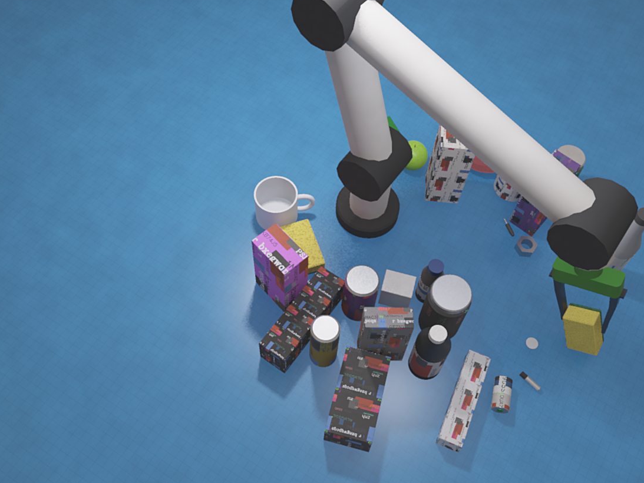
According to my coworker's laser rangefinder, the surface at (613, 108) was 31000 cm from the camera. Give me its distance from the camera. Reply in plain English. About 171.4 cm, going by the photo. Is 31000 cm a typo?
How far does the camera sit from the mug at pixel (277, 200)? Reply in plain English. Roughly 154.9 cm.
